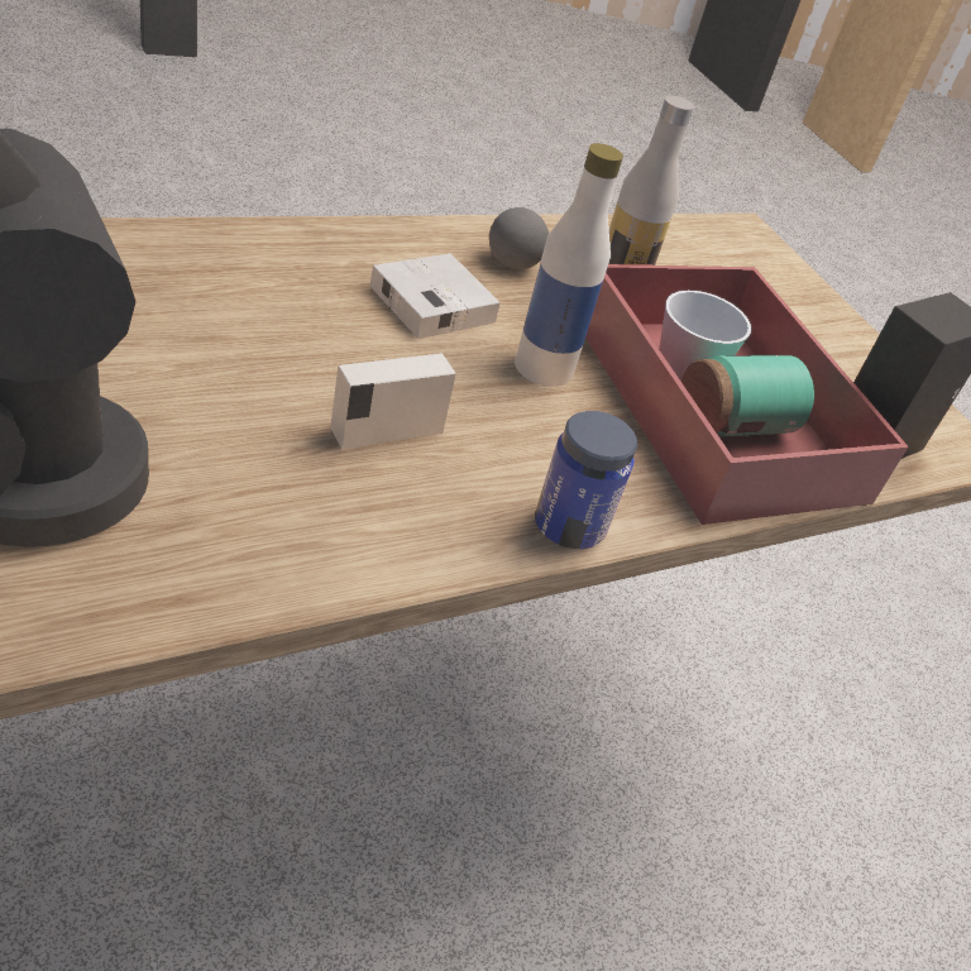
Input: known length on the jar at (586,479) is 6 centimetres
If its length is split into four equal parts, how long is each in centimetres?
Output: 1.5
